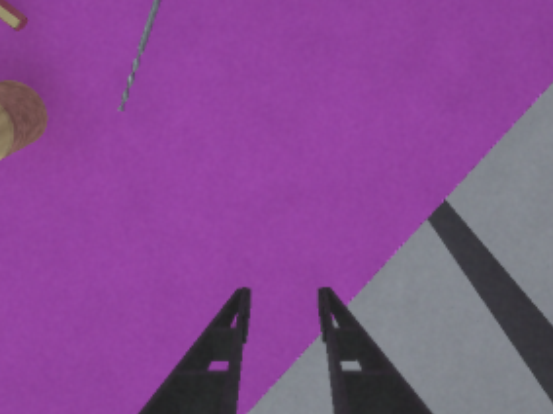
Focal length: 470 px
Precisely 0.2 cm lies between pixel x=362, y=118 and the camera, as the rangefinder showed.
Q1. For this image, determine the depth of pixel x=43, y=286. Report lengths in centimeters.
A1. around 27.6 cm

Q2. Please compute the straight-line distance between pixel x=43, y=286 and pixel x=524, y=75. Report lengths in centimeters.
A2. around 27.9 cm

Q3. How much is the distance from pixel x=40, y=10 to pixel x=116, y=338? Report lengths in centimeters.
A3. around 18.6 cm

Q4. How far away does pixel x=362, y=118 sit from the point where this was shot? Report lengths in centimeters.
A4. Roughly 23.4 cm. The 0.2 cm figure must have the wrong number or unit.

